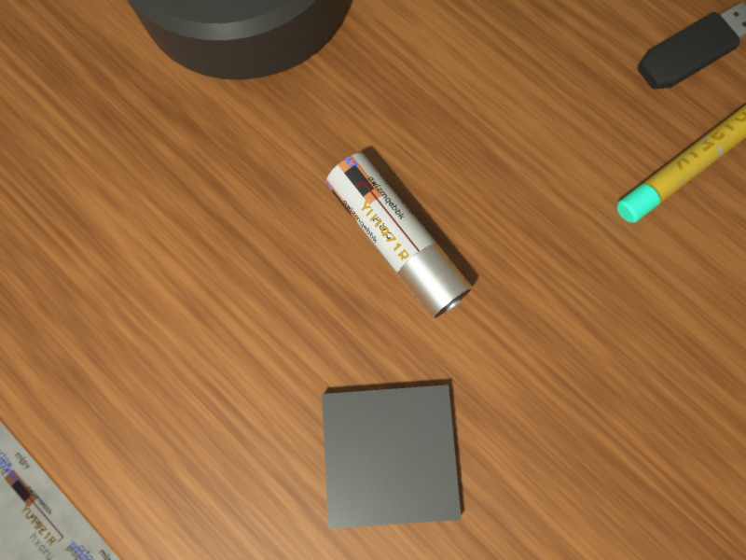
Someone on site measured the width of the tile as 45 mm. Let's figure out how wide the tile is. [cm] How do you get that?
Real size ≈ 4.5 cm (as stated)
So the width is 4.5 cm.
